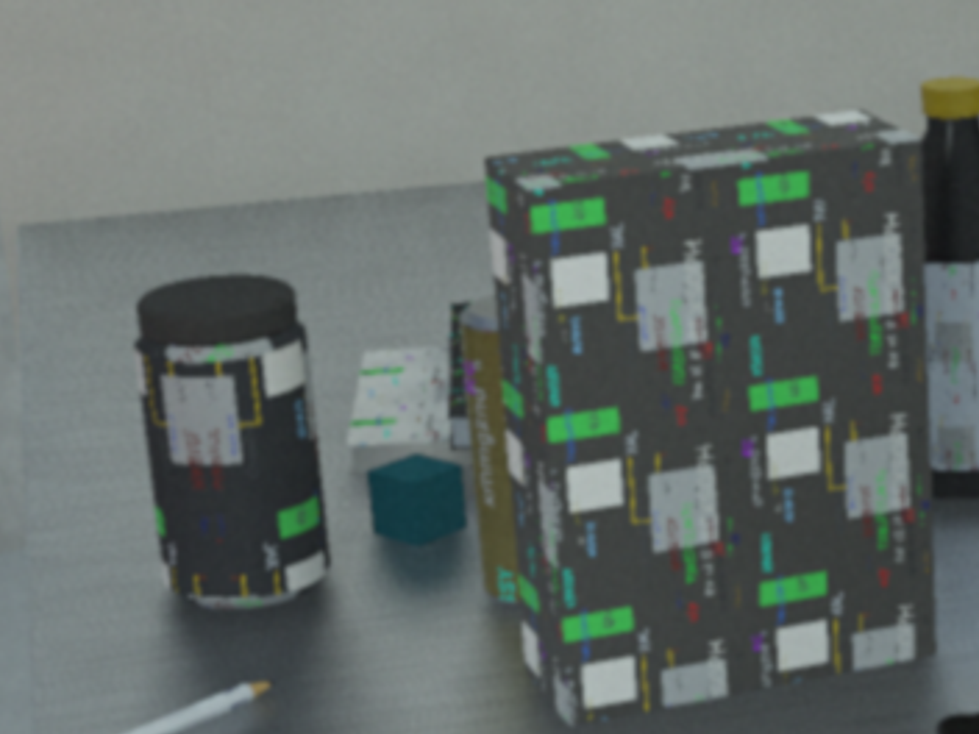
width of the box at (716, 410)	0.17 m.
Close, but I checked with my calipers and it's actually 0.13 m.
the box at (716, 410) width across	0.13 m.
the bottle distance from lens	1.11 m.
